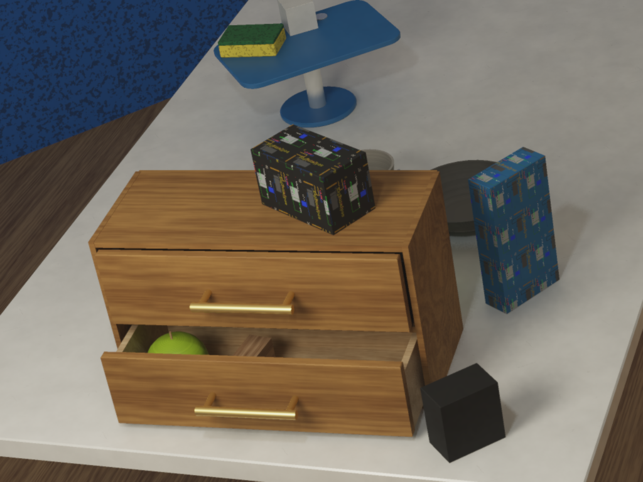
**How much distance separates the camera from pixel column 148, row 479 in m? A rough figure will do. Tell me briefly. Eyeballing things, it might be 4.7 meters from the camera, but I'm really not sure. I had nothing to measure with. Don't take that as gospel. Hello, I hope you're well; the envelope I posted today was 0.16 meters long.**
3.6 meters from the camera.

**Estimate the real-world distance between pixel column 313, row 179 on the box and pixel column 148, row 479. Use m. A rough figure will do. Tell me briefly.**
They're about 1.7 meters apart.

